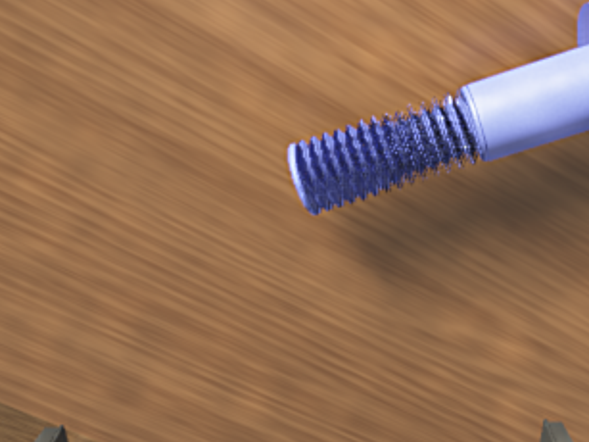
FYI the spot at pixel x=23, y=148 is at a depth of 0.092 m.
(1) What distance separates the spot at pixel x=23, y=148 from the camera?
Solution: According to the information above, 0.092 m.
